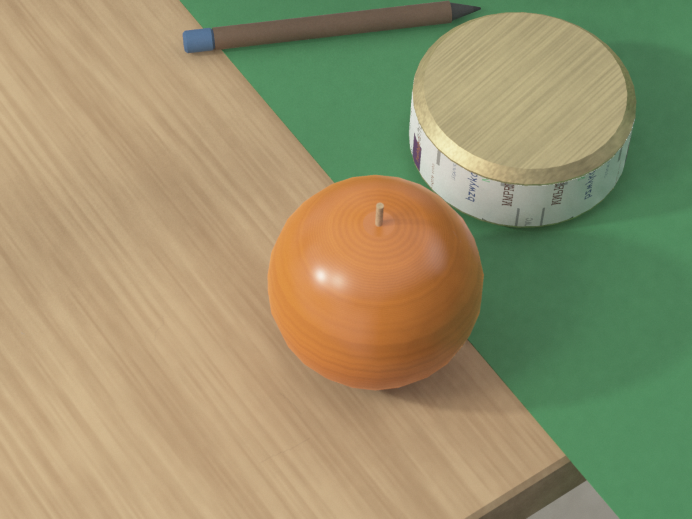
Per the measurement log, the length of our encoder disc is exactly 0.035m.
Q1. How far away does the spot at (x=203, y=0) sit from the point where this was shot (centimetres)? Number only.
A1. 83.9

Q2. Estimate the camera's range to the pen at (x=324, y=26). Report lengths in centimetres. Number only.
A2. 82.2

